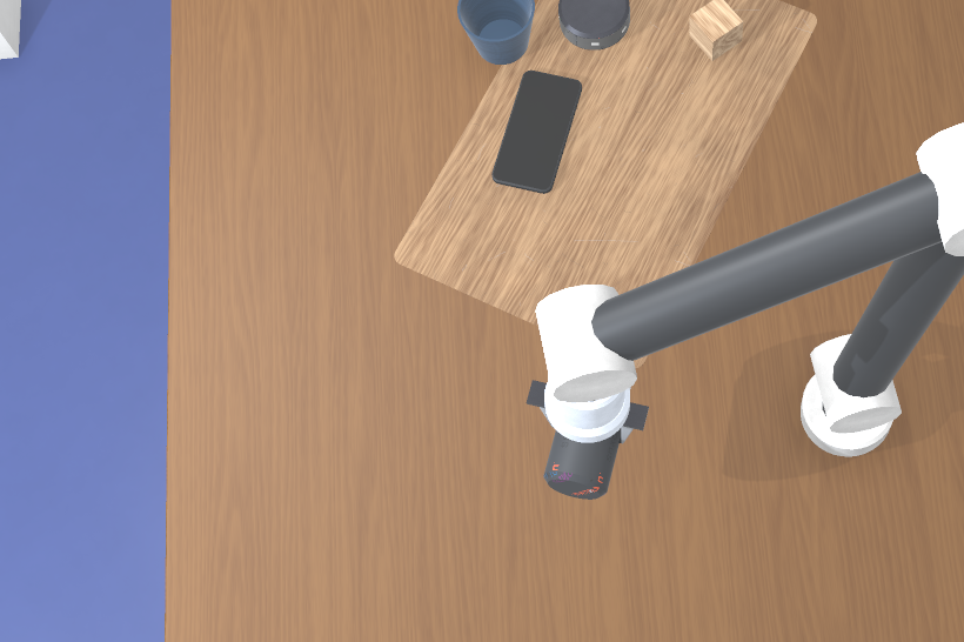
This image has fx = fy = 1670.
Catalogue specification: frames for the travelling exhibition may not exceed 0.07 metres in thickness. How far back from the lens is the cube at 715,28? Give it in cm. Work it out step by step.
Physical size ≈ 5.5 cm
Opposite edges: (696, 41), (736, 14)
Size in pixels = sqrt((736 - 696)^2 + (41 - 14)^2) = 48 px
Depth = focal length * physical size / size in pixels = 1670 * 5.5 / 48 = 191.4 cm
